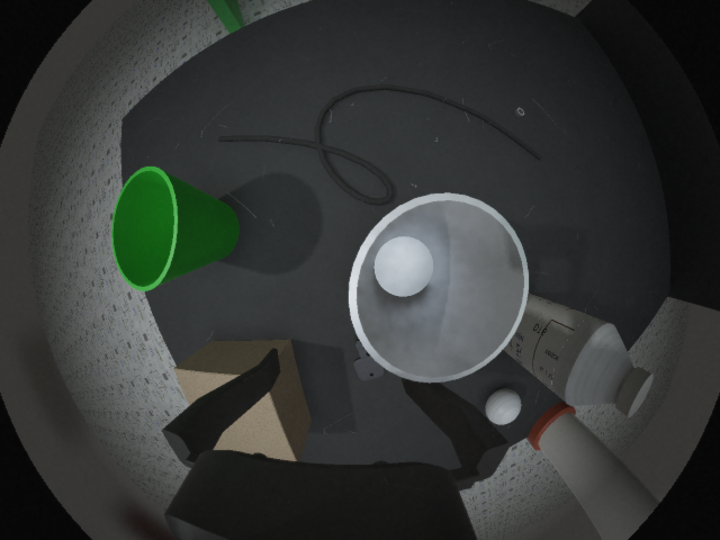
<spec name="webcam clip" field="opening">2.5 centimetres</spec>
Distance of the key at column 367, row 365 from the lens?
about 21.3 centimetres

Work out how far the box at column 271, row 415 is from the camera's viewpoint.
about 15 centimetres

